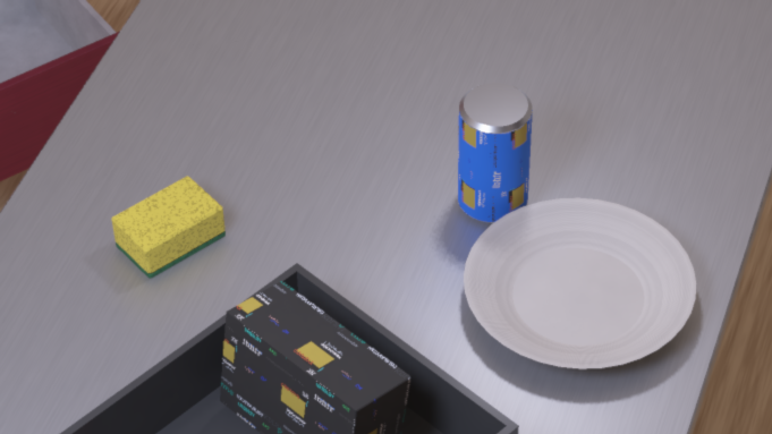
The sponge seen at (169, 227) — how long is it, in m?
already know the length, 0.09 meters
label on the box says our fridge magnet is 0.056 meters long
0.09 meters

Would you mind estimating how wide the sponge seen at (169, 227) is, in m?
0.06 meters

